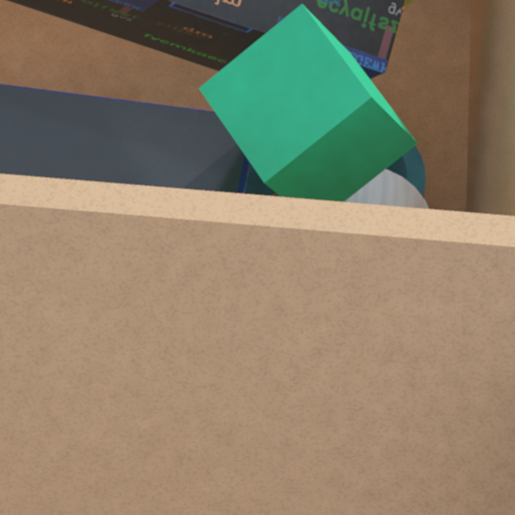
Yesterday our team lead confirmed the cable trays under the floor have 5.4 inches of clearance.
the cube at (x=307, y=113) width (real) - 2 inches
